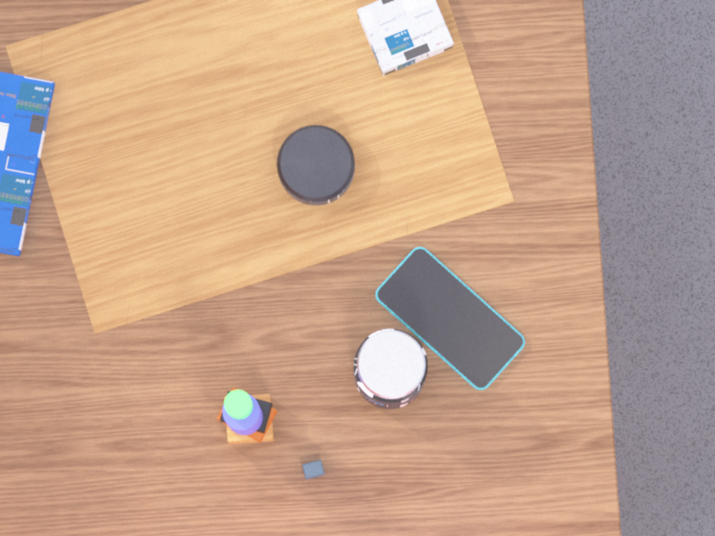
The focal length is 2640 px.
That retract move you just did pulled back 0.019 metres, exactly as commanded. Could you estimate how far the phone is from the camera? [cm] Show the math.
Real size ≈ 7.8 cm
Edges: (426, 345), (474, 291)
Size in pixels = √((474 - 426)² + (345 - 291)²) = 72 px
Depth = focal length · real size / size in pixels = 2640 · 7.8 / 72 = 286.0 cm
